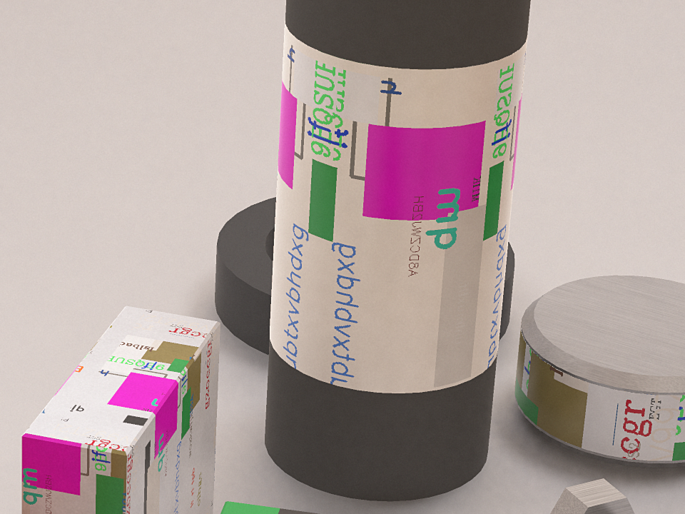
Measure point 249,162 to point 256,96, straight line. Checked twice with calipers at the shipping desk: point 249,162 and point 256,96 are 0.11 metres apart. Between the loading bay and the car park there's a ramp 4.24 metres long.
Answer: 0.11 metres
